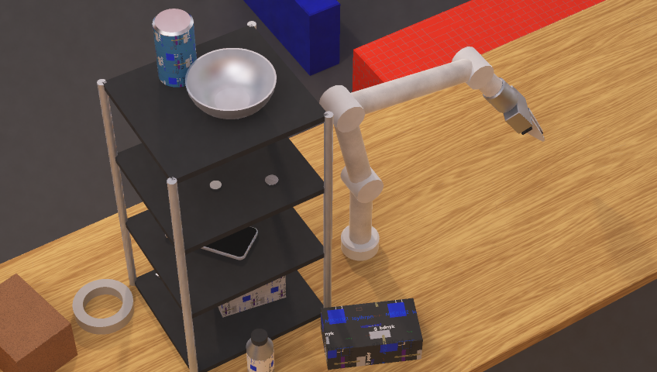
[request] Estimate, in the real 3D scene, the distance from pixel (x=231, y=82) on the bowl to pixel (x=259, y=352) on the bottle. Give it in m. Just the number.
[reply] 0.51
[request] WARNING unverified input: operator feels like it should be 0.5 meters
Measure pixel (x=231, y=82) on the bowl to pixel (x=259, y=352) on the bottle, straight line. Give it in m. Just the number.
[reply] 0.51
